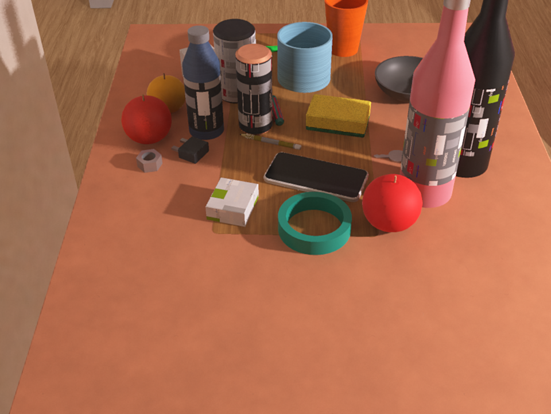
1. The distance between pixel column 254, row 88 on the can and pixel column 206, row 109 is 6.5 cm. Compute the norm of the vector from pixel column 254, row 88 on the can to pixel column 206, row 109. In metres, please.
0.065
